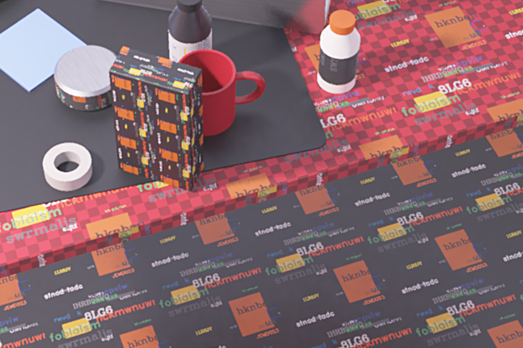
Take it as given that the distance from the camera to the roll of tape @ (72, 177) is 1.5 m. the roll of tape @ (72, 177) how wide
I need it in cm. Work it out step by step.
Distance from the camera ≈ 150.0 cm (as stated)
Endpoints: (44, 166), (91, 166)
Span in pixels = 91 - 44 = 47 px
Focal length ≈ 1240 px
Physical span = distance from the camera · span in pixels / focal length = 150.0 · 47 / 1240 = 5.7 cm
